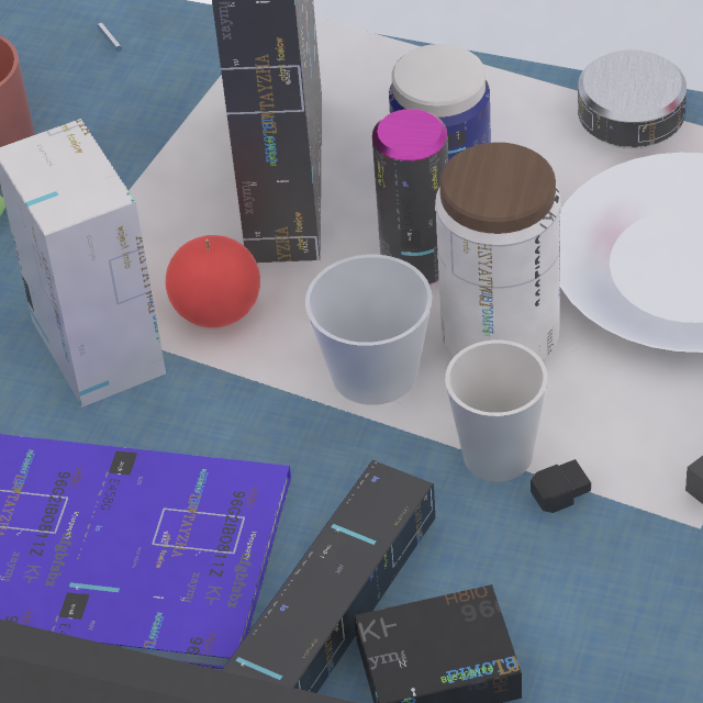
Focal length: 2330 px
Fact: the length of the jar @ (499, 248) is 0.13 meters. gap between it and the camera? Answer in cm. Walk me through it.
Real size ≈ 13.0 cm (as stated)
Edges: (497, 142), (497, 339)
Size in pixels = 339 − 142 = 197 px
Depth = focal length × real size / size in pixels = 2330 × 13.0 / 197 = 153.8 cm
